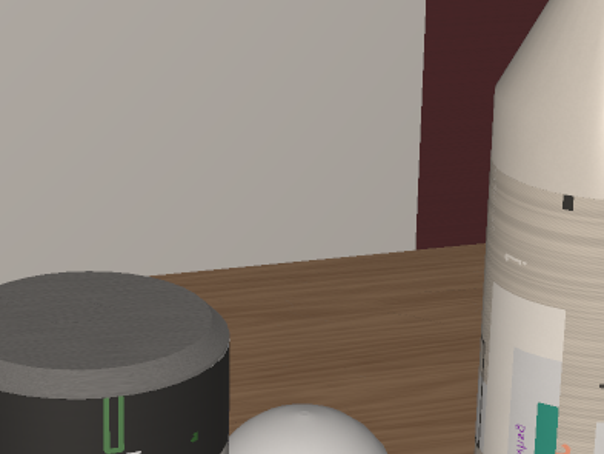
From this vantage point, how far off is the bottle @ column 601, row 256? approximately 552 millimeters
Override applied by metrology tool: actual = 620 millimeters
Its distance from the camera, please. 620 millimeters
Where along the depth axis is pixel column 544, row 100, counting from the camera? approximately 616 millimeters
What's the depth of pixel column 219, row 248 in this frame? approximately 1661 millimeters
